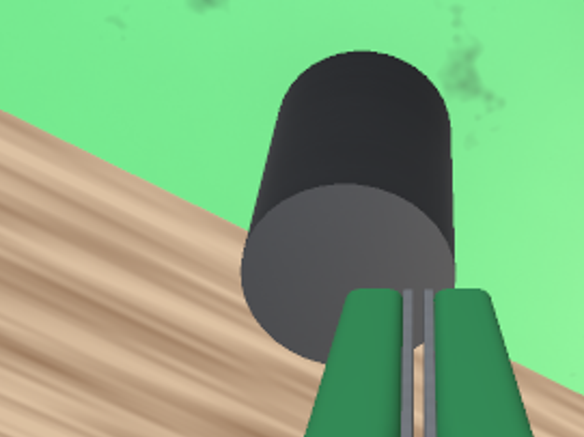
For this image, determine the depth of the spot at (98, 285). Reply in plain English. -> Approximately 24.5 cm.
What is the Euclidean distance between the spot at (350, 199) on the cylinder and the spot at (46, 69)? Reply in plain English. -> That's roughly 7.2 cm.
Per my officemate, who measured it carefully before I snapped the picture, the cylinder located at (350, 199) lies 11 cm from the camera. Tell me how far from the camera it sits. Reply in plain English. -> Depth: 11 cm.
